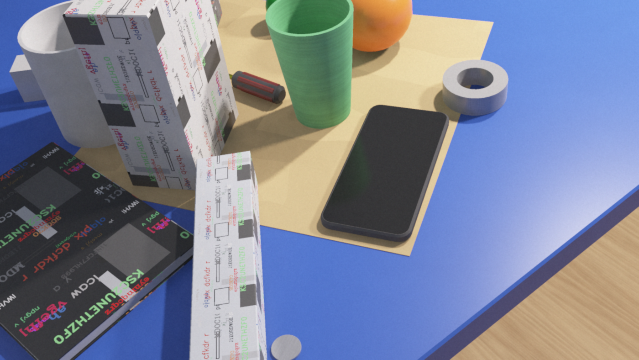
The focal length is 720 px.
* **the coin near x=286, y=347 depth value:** 47 centimeters.
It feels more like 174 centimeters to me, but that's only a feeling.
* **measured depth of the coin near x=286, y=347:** 47 centimeters.
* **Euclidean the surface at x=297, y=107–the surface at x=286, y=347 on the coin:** 23 centimeters.
